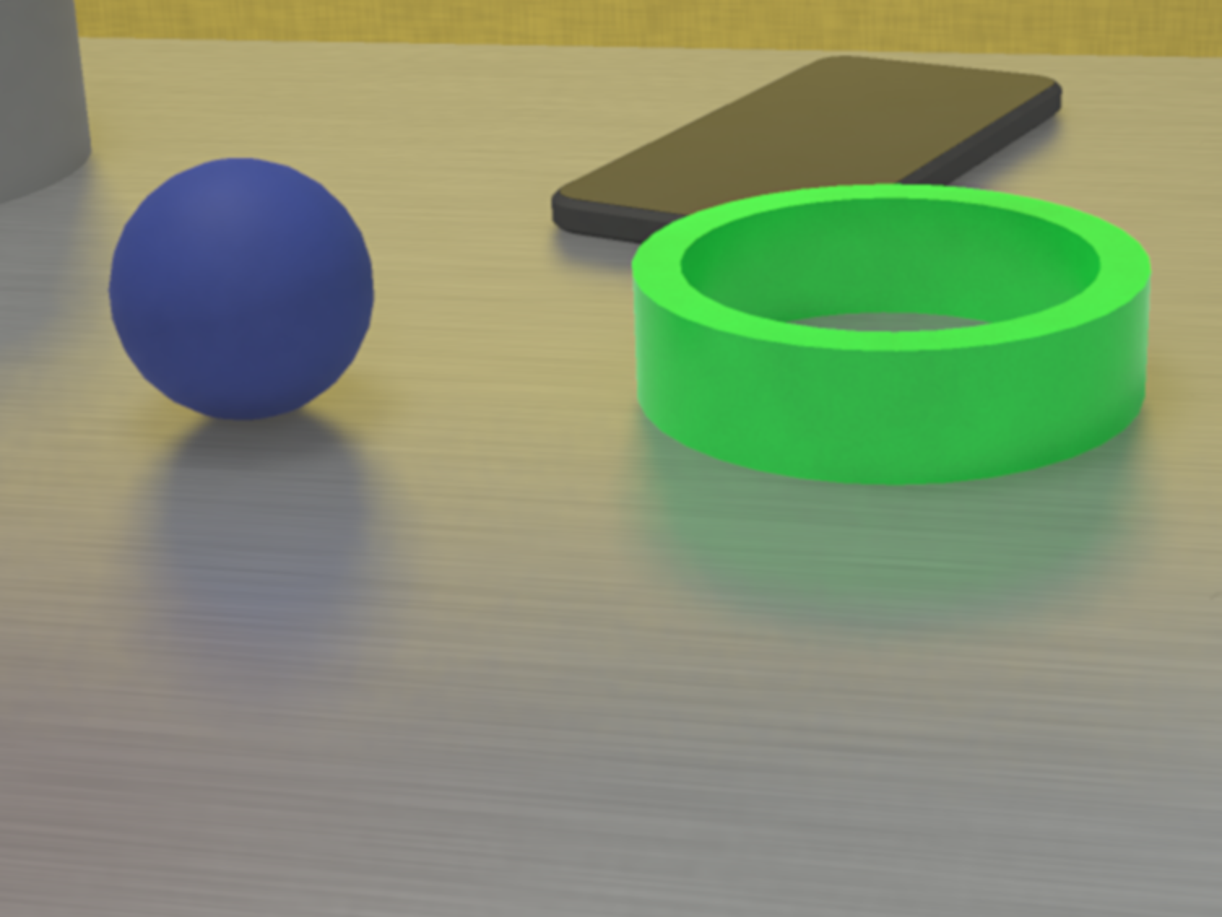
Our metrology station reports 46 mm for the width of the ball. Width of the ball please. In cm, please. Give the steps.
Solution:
Physical span = 4.6 cm, as given
There's nothing to calculate: the width is 4.6 cm.
